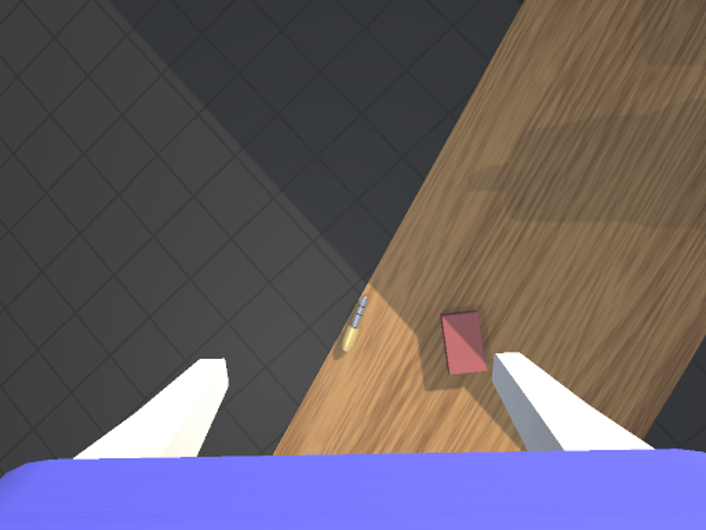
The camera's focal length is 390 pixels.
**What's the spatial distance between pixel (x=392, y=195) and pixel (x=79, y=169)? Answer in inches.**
12.5

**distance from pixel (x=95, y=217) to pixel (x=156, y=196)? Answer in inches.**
2.7

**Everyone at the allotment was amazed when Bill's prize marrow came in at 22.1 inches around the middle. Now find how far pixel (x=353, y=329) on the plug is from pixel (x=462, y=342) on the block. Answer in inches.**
3.7

